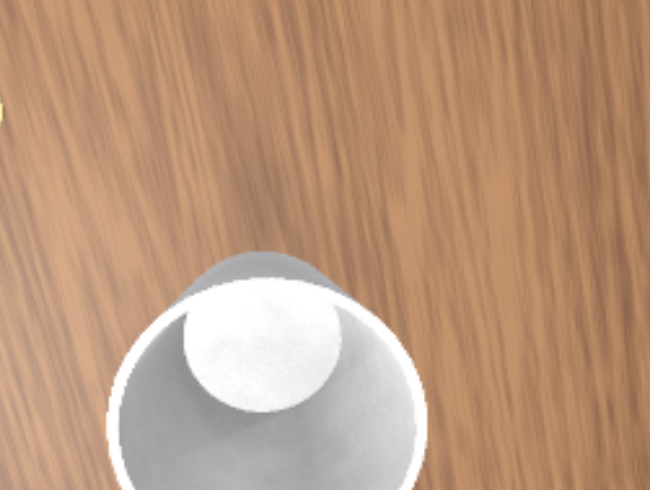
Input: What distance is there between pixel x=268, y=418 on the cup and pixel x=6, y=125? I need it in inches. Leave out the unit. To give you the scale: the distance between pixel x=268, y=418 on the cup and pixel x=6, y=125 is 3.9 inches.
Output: 3.9
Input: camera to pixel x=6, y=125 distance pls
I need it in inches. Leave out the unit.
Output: 9.2
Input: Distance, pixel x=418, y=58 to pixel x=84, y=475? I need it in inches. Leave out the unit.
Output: 5.5
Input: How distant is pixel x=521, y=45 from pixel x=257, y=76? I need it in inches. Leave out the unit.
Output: 2.5
